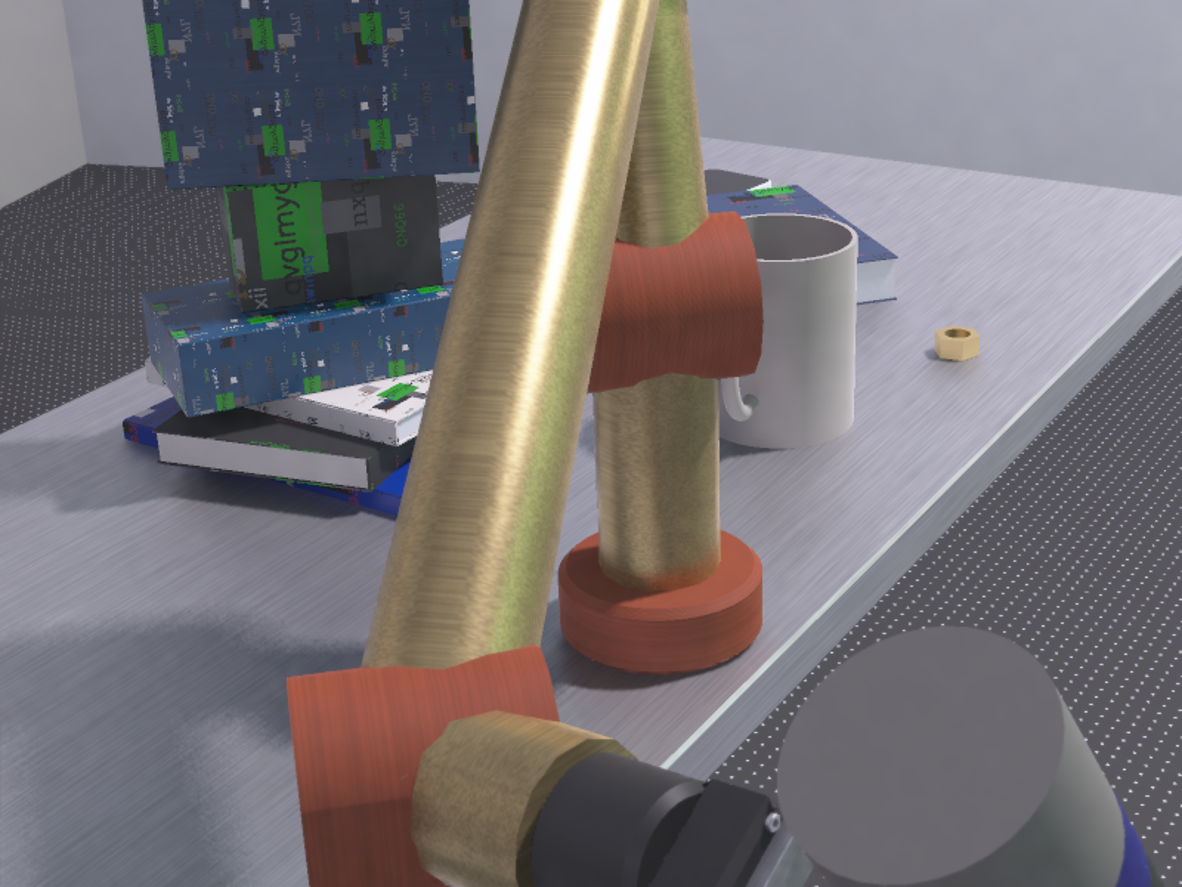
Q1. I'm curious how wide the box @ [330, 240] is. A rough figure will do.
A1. about 7 cm

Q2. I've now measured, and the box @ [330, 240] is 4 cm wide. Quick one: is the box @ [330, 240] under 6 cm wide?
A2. yes

